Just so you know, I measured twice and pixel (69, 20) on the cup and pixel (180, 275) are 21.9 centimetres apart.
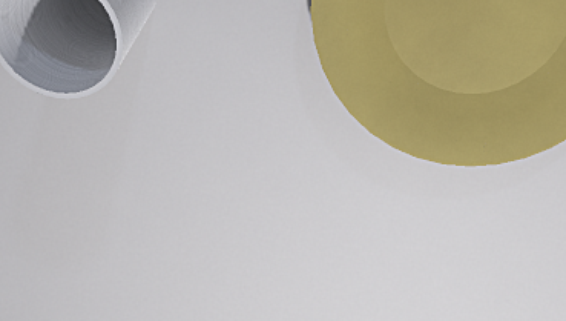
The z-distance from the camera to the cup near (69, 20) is 40.5 centimetres.
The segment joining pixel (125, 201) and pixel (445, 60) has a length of 25.6 centimetres.
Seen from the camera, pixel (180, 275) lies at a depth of 53 centimetres.
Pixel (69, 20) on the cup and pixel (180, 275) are 21.9 centimetres apart.
